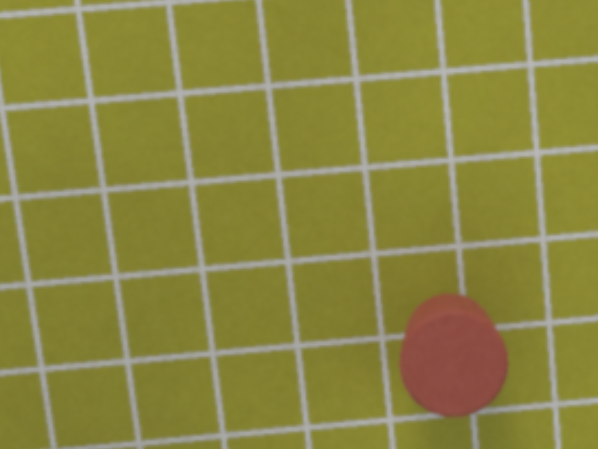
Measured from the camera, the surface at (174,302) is 0.311 m away.
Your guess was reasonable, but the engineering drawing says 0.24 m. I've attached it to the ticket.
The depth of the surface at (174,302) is 0.24 m.
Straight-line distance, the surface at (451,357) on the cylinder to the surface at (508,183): 0.064 m.
